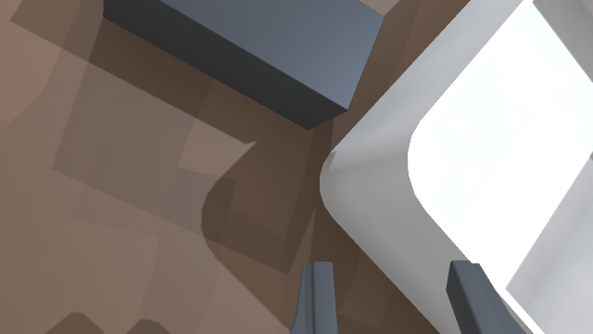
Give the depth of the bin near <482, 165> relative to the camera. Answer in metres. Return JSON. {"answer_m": 0.292}
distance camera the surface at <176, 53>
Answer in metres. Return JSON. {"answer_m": 0.229}
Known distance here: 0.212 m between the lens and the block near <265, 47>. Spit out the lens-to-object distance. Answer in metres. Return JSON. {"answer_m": 0.212}
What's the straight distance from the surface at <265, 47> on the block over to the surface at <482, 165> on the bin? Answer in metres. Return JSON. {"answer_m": 0.165}
